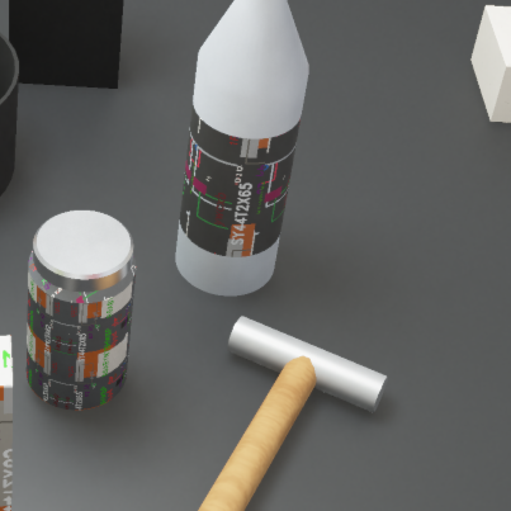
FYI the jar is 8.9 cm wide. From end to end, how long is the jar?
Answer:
Around 18.5 cm
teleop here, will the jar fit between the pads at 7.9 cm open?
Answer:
No
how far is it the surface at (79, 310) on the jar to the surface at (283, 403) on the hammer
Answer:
Around 21.5 cm
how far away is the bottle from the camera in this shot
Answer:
Around 123.4 cm
